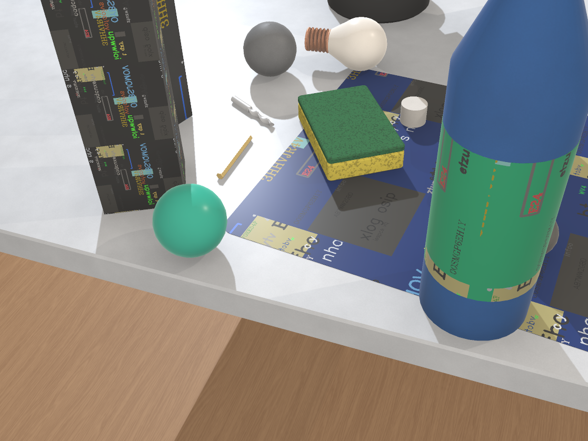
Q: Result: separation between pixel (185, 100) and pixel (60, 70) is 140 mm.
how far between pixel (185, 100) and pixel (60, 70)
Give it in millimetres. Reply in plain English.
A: The straight-line distance between pixel (185, 100) and pixel (60, 70) is 140 mm.
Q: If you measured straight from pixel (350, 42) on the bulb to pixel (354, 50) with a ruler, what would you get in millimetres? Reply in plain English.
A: A straight line from pixel (350, 42) on the bulb to pixel (354, 50) would be 6 mm long.
